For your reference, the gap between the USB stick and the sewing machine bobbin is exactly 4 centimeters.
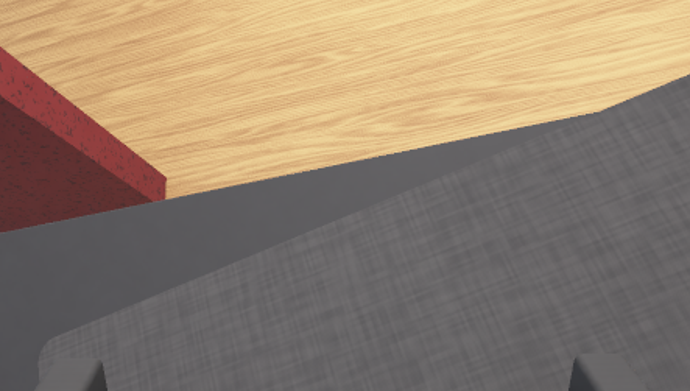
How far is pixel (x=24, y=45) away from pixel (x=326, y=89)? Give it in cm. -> 111 centimeters
